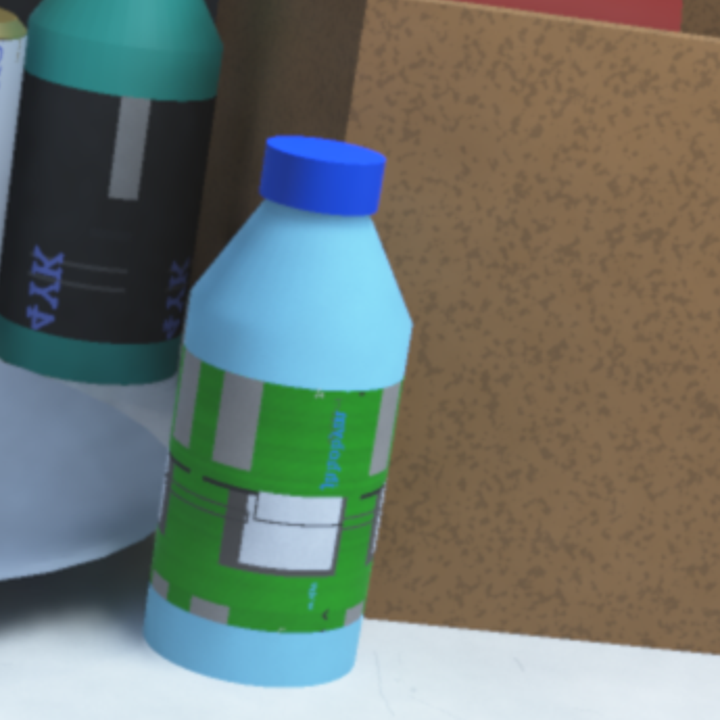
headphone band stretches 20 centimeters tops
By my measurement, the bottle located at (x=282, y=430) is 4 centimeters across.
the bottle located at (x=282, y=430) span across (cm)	4
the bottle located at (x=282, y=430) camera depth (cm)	45.6
